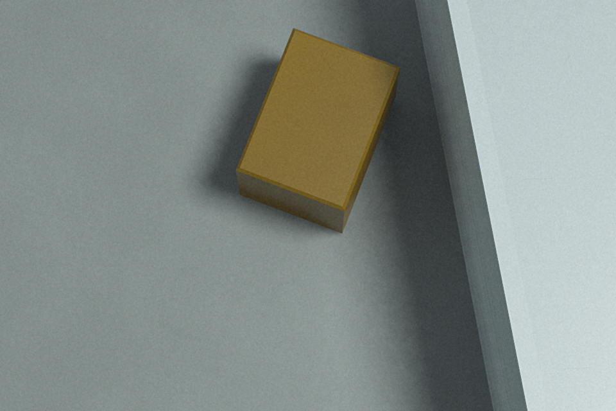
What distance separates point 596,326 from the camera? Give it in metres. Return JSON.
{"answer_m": 0.553}
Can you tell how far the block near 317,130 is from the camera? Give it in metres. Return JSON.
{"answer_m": 0.533}
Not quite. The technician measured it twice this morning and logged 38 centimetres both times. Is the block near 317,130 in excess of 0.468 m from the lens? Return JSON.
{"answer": false}
